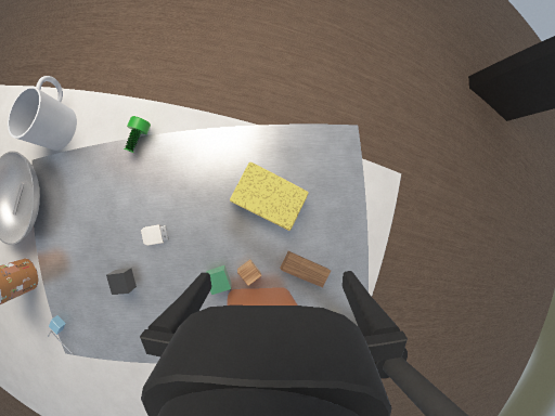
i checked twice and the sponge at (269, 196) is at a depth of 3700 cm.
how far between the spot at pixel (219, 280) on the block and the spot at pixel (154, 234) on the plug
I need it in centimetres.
12.7 cm.
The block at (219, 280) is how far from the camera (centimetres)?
35.6 cm.
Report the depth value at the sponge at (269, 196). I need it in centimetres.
3700 cm can't be right. It looks like about 36.5 cm.
